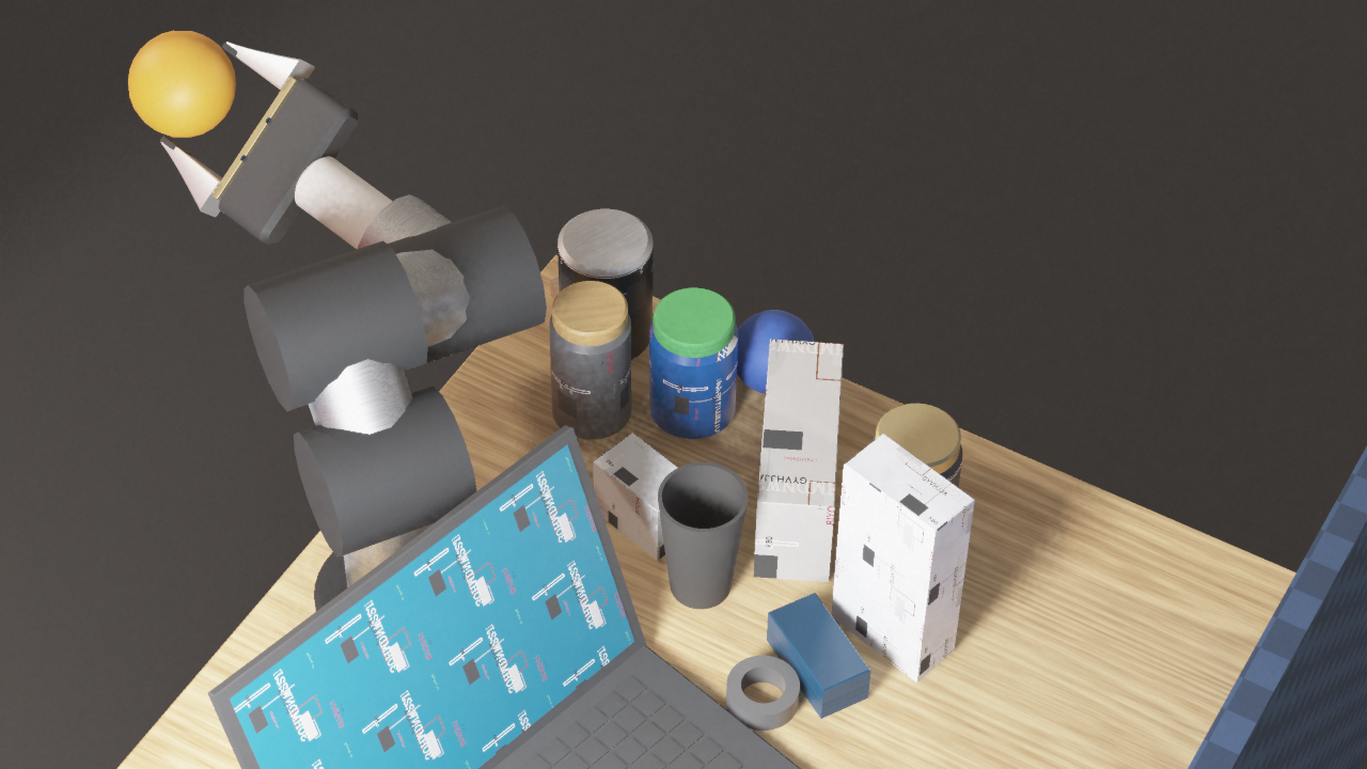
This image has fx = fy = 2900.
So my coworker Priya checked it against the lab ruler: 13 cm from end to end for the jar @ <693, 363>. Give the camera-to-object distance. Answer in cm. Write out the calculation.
Actual size ≈ 13.0 cm (from the question)
Opposite edges: (693, 288), (693, 438)
Apparent size = 438 − 288 = 150 px
Depth = focal length × actual size ÷ apparent size = 2900 × 13.0 ÷ 150 = 251.3 cm
